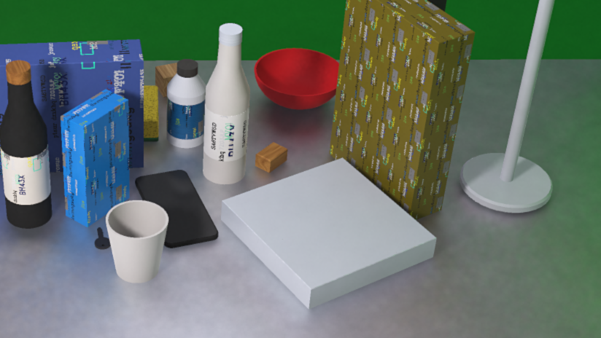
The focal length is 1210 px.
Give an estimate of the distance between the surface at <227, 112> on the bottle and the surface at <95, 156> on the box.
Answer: 0.19 m.
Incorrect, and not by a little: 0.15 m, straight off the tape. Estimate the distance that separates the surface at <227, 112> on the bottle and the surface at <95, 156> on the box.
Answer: 0.15 m.
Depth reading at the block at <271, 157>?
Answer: 1.34 m.
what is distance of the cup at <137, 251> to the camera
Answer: 1.15 m.
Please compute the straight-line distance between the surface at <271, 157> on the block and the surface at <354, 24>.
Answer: 0.18 m.
